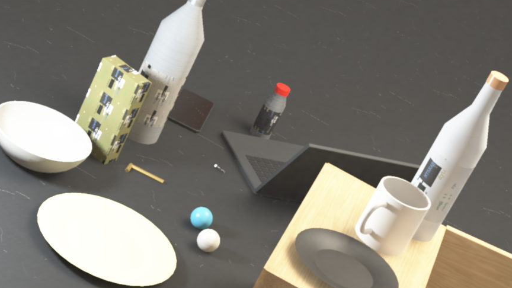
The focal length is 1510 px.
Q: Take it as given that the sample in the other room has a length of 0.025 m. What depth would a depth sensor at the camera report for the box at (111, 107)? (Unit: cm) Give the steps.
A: True size ≈ 17.0 cm
Edge pixels: (92, 147), (129, 65)
Size in the image = √((129 − 92)² + (147 − 65)²) = 90 px
Depth = focal length × true size ÷ size in the image = 1510 × 17.0 ÷ 90 = 285.2 cm
